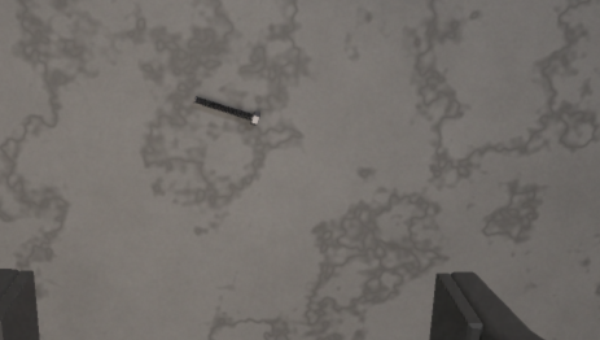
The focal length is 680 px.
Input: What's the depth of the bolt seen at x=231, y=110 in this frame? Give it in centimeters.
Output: Roughly 32.6 cm.
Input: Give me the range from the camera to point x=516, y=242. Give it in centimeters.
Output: Roughly 37.3 cm.
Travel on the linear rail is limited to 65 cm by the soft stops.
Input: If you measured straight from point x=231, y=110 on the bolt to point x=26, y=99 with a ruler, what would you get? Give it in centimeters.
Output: Roughly 9.9 cm.
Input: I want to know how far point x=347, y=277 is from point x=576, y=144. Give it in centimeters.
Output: Roughly 13.5 cm.
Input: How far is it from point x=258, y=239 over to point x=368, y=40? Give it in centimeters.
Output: Roughly 11.5 cm.
